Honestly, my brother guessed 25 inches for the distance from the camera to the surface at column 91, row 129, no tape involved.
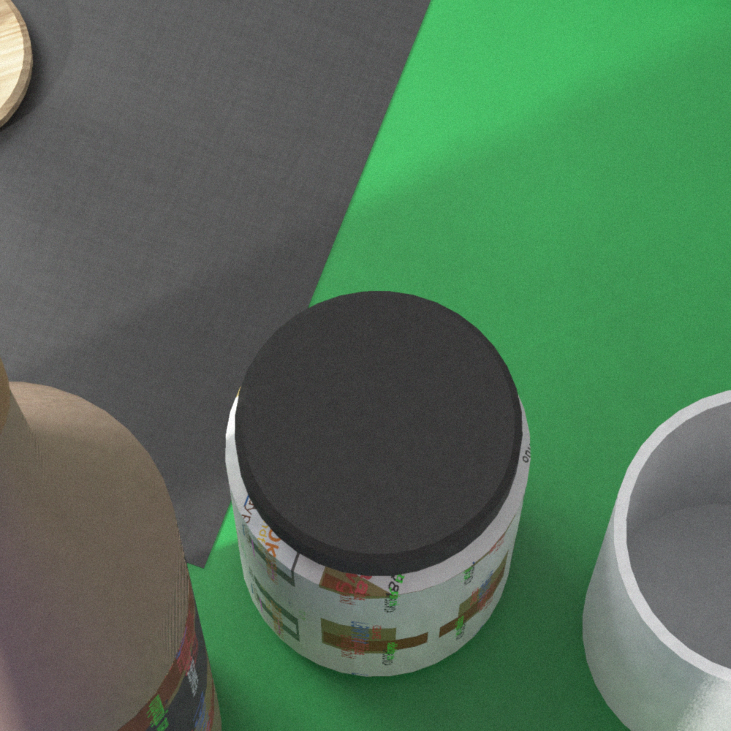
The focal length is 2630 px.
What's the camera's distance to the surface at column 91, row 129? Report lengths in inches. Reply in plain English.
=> The distance from the camera to the surface at column 91, row 129 is 31 inches.
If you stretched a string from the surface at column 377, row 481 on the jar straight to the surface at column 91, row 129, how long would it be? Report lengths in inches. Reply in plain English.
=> In the real scene, the surface at column 377, row 481 on the jar and the surface at column 91, row 129 are separated by 7.9 inches, point to point.
